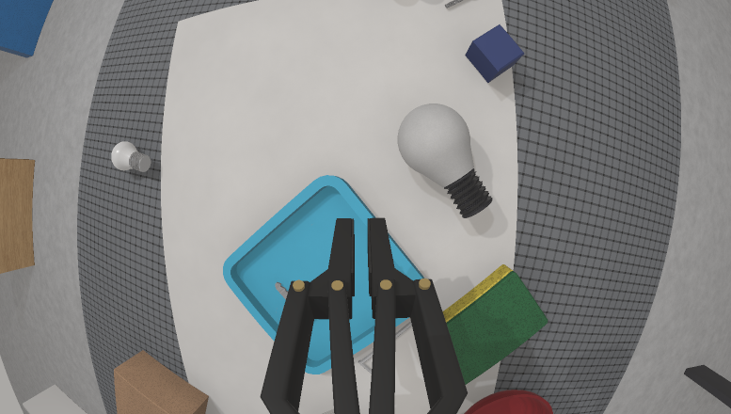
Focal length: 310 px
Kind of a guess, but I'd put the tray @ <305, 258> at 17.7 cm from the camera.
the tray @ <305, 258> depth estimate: 24 cm
